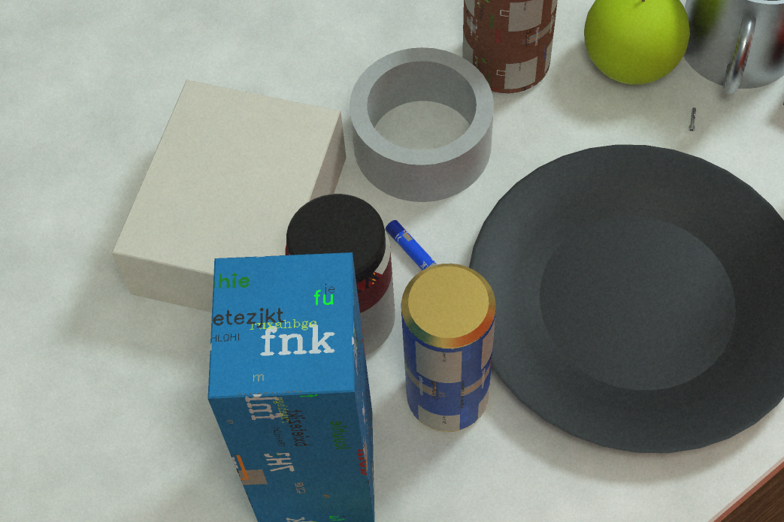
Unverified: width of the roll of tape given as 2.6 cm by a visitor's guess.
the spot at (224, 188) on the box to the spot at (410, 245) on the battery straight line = 13.1 cm
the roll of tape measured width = 9.7 cm
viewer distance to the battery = 87.2 cm
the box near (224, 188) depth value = 83.8 cm
